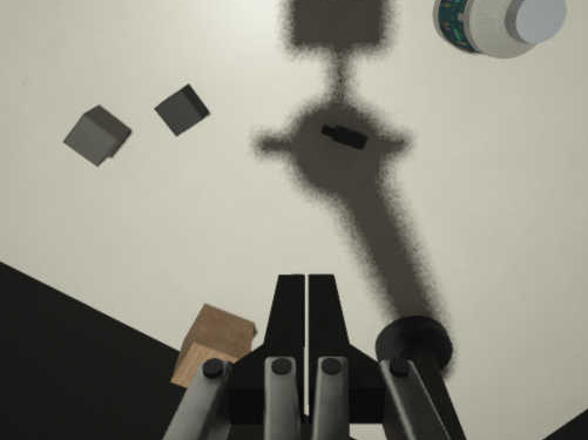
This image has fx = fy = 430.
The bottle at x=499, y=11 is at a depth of 258mm.
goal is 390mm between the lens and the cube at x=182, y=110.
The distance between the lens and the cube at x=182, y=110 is 358mm.
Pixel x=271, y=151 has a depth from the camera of 406mm.
